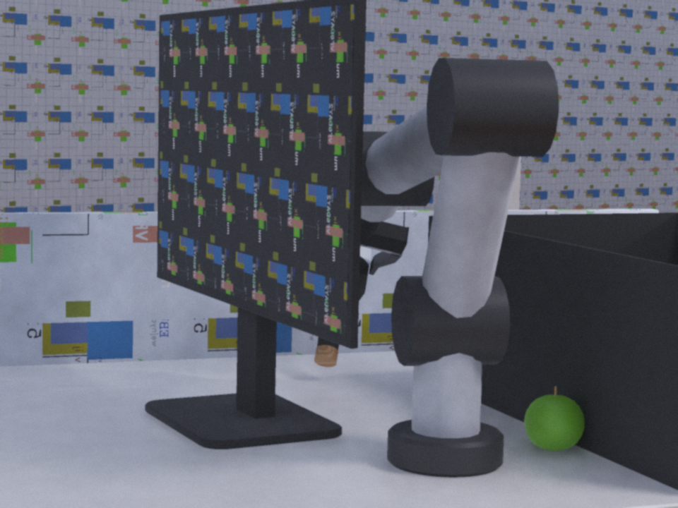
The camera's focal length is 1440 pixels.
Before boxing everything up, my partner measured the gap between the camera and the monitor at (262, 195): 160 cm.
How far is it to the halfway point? 80 cm.
